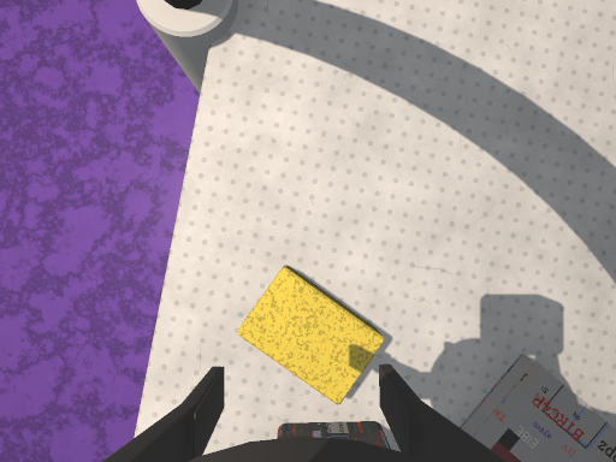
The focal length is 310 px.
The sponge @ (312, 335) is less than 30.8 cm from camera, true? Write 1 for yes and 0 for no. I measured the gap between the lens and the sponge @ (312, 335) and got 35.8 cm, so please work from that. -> 0
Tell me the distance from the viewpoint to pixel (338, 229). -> In camera coordinates, pixel (338, 229) has a depth of 39.5 cm.
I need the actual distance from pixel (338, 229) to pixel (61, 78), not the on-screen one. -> The vector from pixel (338, 229) to pixel (61, 78) has a length of 188.3 cm.
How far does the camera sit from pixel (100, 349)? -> Measured from the camera, pixel (100, 349) is 155.4 cm away.
